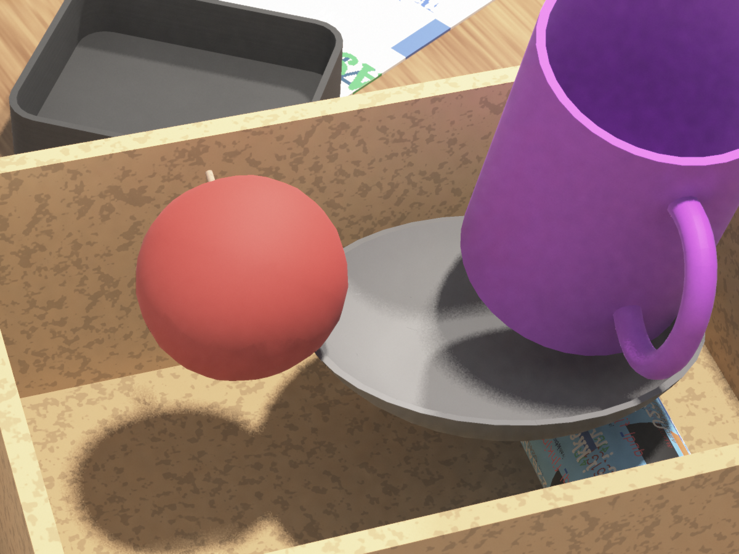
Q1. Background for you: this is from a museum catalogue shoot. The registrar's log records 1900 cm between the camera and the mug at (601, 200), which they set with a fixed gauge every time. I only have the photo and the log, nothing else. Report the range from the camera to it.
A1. That 1900 cm doesn't fit this picture. I'd estimate 65.5 cm.

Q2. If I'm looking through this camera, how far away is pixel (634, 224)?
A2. 66.1 cm

